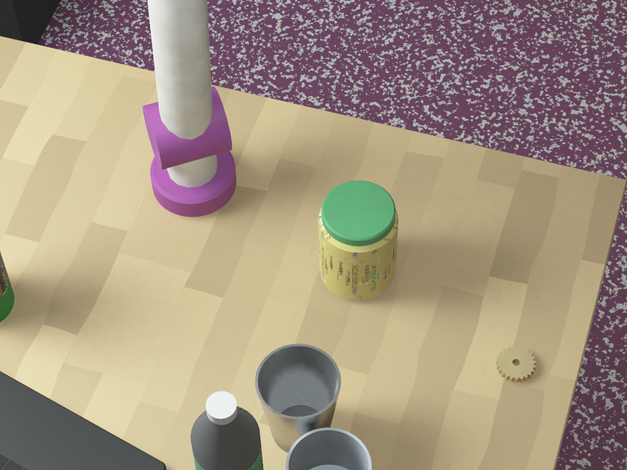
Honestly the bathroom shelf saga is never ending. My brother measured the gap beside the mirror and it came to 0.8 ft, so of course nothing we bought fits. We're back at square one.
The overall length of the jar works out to 0.5 ft.
